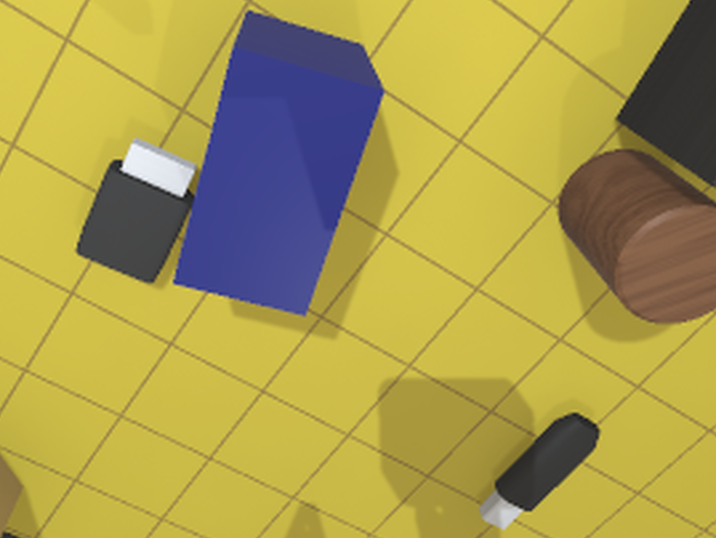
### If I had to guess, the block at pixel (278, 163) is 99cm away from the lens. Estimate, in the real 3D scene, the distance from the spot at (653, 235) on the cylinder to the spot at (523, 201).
Roughly 4.4cm in a straight line.

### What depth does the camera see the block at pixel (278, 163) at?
About 14cm.

